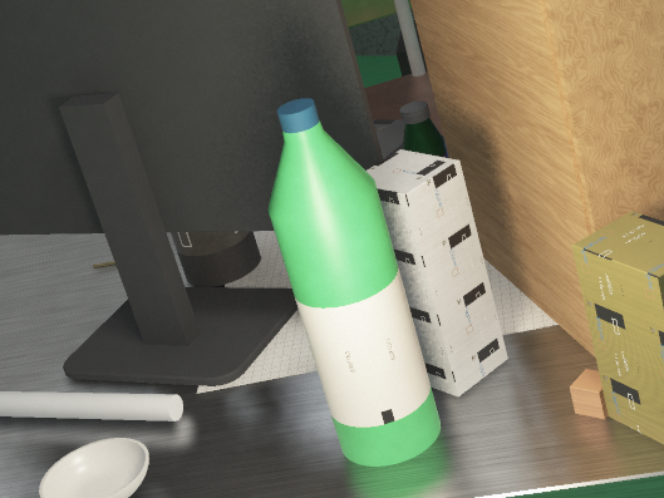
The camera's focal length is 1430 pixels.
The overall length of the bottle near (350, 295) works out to 317 millimeters.
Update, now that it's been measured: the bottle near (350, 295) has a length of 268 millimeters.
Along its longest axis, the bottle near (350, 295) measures 268 millimeters.
